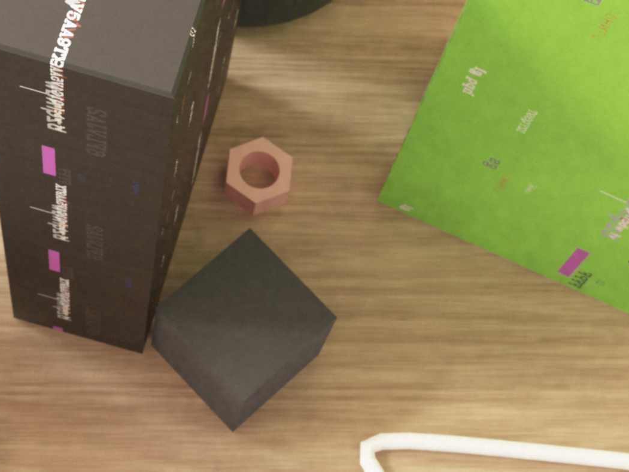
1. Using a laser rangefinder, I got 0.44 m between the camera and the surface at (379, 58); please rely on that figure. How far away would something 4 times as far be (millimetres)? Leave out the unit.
1760
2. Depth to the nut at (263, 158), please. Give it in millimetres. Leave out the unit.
418
